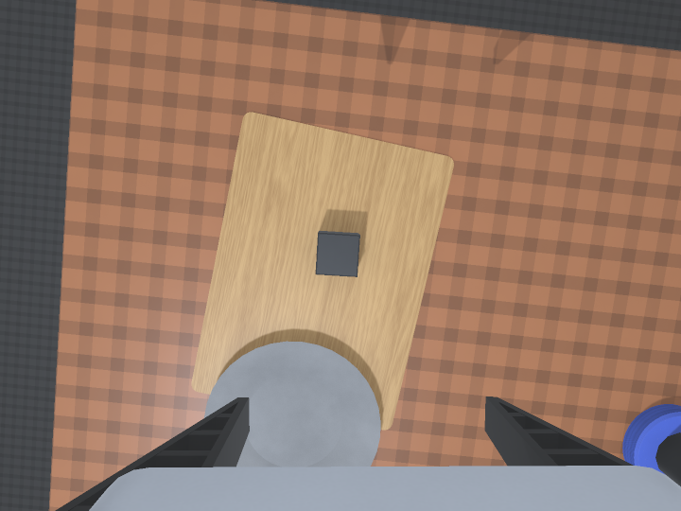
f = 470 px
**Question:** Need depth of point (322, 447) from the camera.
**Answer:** 0.486 m.

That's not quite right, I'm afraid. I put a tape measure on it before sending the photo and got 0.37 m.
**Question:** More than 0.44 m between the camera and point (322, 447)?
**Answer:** No.

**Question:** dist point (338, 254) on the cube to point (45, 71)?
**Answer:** 0.933 m.

